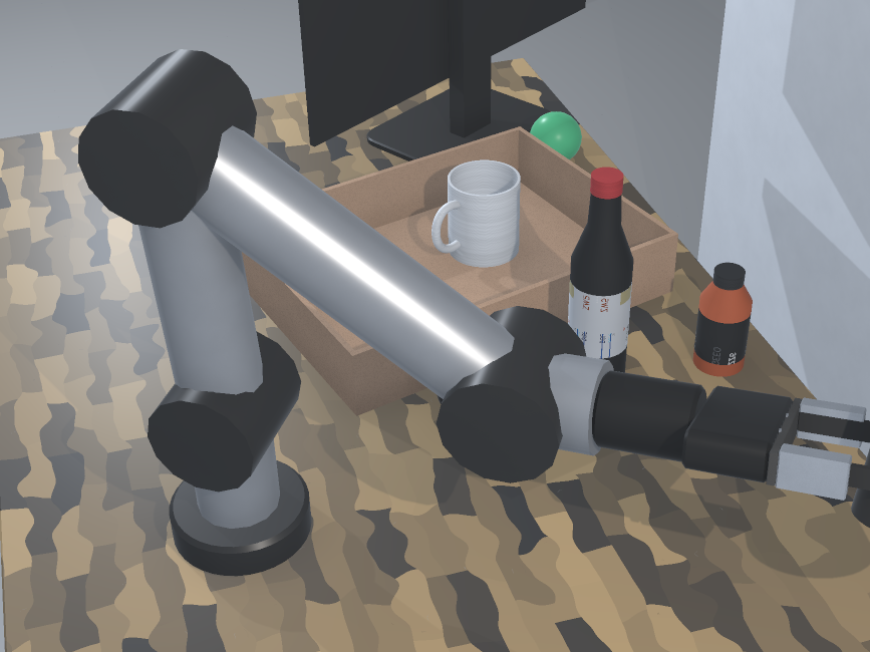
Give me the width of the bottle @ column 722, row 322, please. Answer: Roughly 0.05 m.
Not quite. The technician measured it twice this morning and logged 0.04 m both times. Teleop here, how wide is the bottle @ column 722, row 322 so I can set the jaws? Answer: 0.04 m.
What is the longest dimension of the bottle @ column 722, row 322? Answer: Roughly 0.09 m.
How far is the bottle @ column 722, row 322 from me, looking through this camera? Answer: Roughly 1.05 m.
